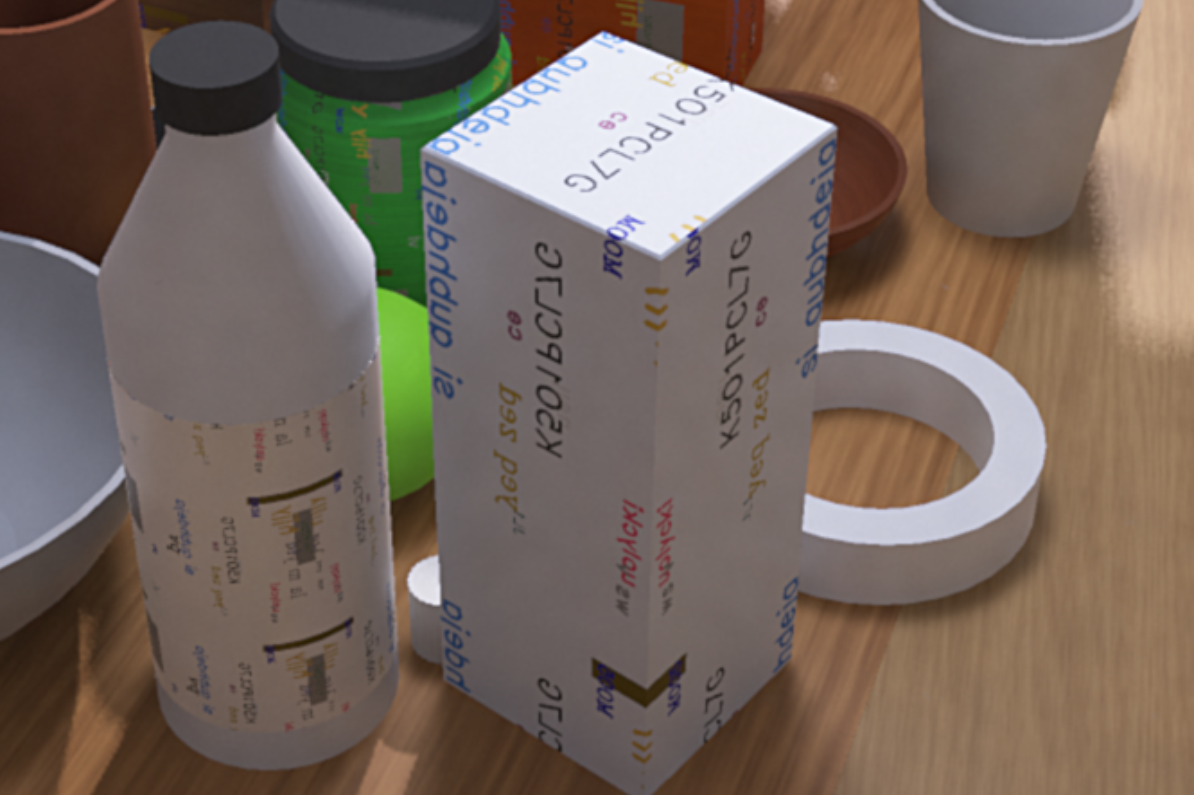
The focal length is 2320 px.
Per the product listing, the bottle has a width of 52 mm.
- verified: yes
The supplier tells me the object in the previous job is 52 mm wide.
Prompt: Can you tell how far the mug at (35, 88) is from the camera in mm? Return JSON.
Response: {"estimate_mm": 585}

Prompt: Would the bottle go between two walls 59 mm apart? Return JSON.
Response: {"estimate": true}

